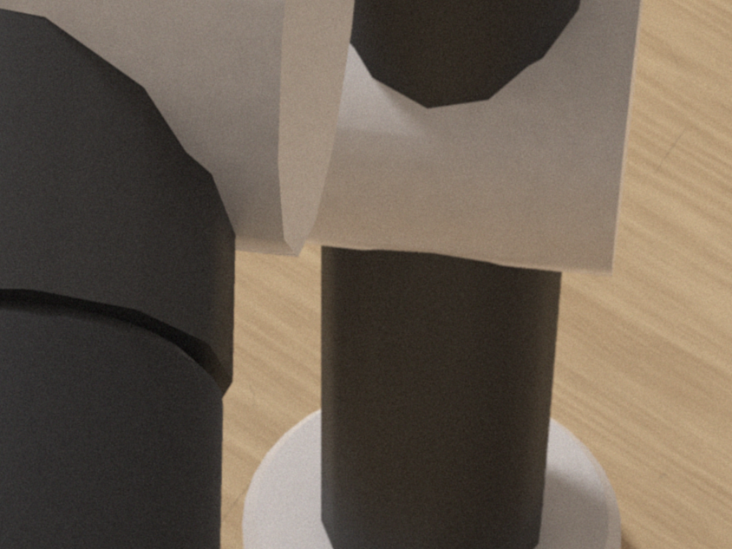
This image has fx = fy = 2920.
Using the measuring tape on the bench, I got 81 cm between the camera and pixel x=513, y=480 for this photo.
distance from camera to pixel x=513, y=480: 81 cm
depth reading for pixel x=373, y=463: 80 cm
